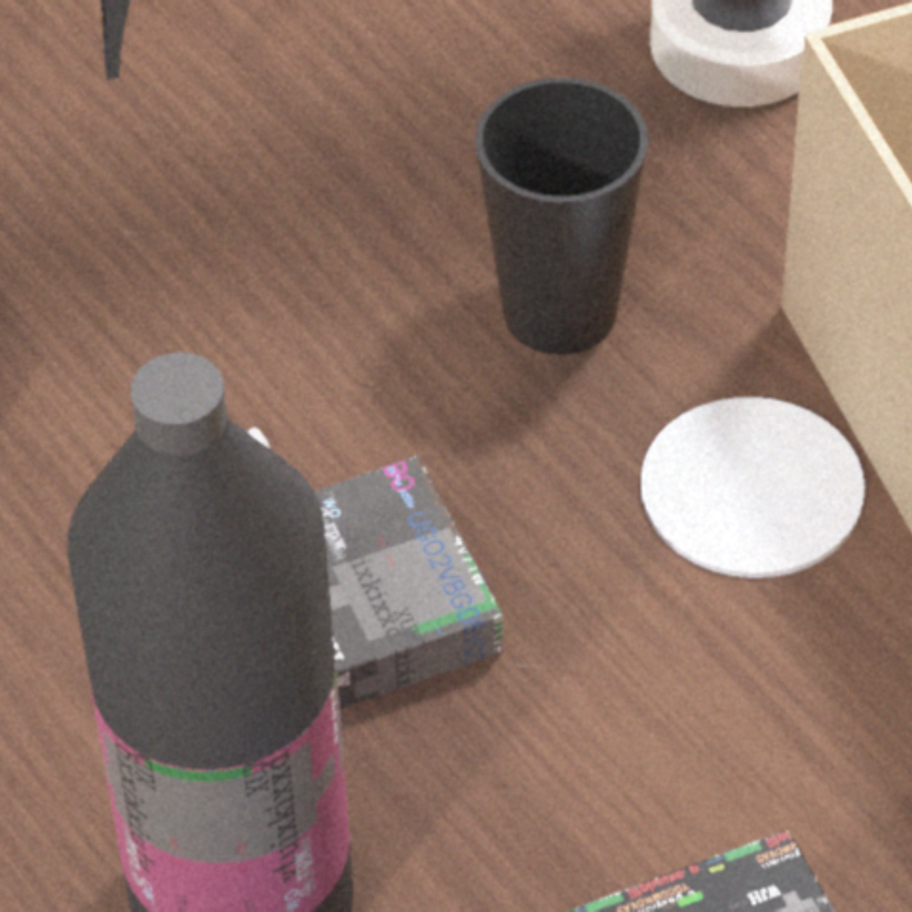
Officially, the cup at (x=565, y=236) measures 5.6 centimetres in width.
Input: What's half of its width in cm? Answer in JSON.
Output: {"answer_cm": 2.8}
